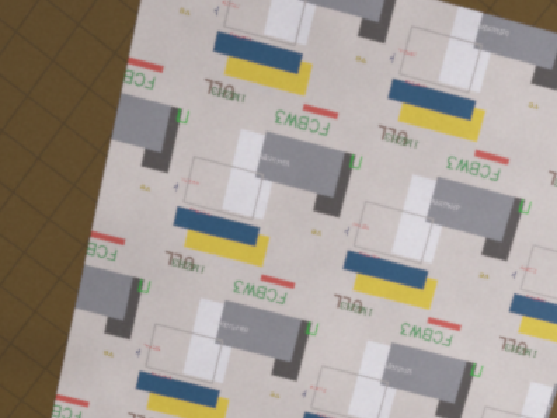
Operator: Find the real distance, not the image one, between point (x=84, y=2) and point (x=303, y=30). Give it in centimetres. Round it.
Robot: Roughly 9 cm.
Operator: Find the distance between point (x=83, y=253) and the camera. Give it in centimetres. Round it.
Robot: That's 29 cm.
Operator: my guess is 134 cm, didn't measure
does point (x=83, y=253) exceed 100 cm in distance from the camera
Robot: No
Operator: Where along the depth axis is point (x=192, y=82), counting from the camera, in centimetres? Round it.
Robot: That's 28 cm.
